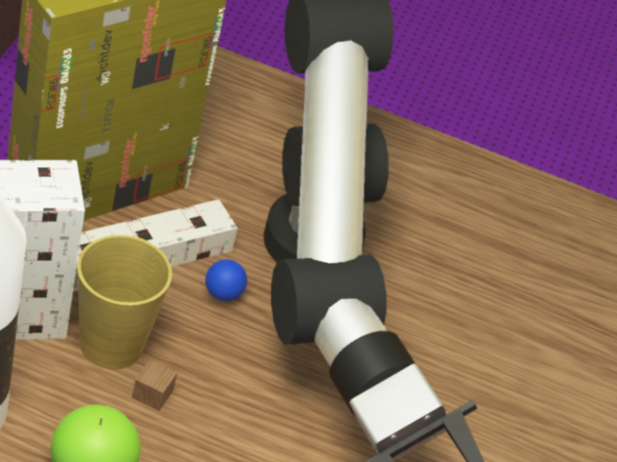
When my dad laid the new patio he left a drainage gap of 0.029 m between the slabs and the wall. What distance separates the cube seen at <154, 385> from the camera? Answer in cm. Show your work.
True size ~ 3.6 cm
Edge pixels: (136, 376), (171, 393)
Apparent size = sqrt((171 - 136)**2 + (393 - 376)**2) = 39 px
Focal length ~ 1690 px
Distance = focal length * true size / apparent size = 1690 * 3.6 / 39 = 156.0 cm
